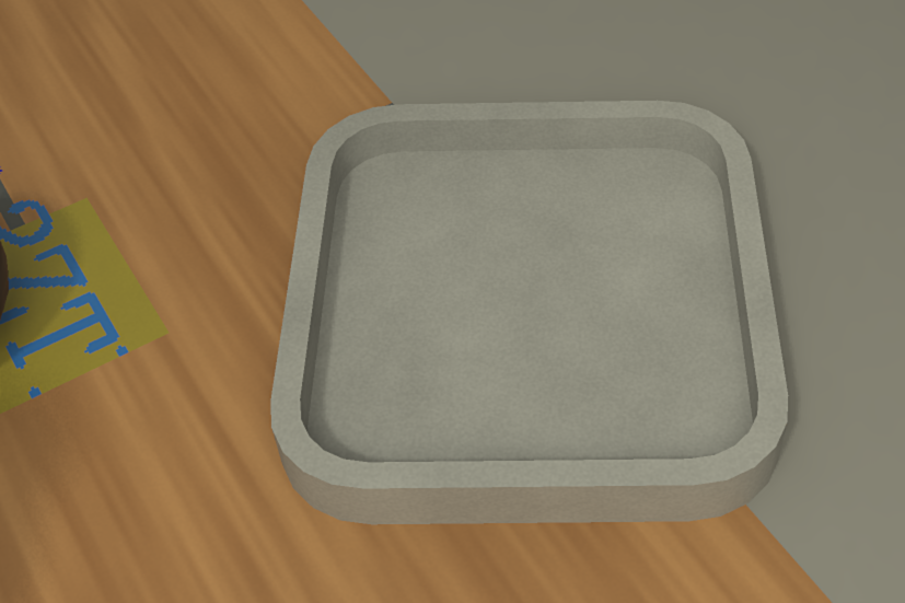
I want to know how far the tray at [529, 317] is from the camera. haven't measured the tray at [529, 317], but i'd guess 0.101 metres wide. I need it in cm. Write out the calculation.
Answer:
Real size: about 9.7 cm
Opposite edges: (284, 314), (774, 309)
Size in pixels = sqrt((774 - 284)^2 + (314 - 309)^2) = 490 px
Focal length: about 1340 px
Depth = focal length * real size / size in pixels = 1340 * 9.7 / 490 = 26.5 cm
